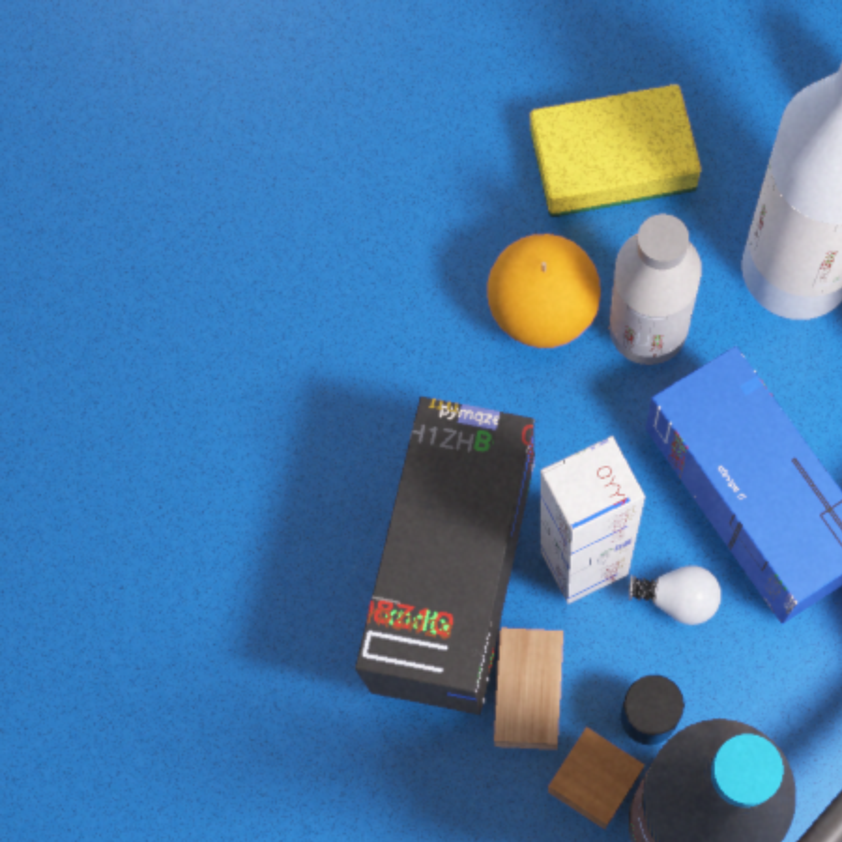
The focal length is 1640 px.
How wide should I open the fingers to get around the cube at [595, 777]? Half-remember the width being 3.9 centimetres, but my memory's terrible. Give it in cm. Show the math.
Depth ≈ 96.7 cm
Edges: (565, 759), (624, 796)
Size in the image = √((624 − 565)² + (796 − 759)²) = 70 px
Actual size = depth × size in the image ÷ focal length = 96.7 × 70 ÷ 1640 = 4.1 cm
